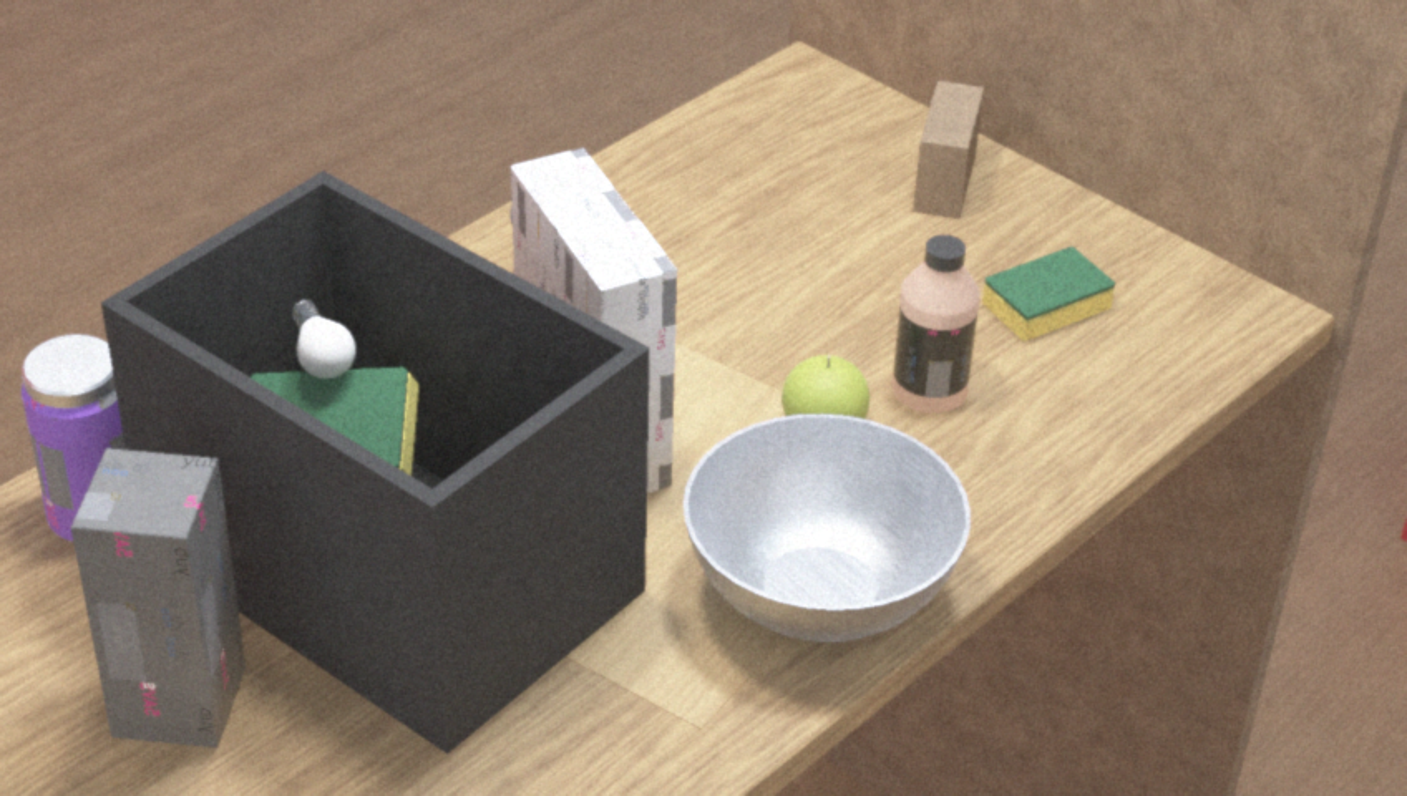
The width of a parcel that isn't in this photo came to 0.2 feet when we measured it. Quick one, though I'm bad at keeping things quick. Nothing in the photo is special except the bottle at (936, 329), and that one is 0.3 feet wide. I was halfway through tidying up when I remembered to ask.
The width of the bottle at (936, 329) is 0.3 feet.
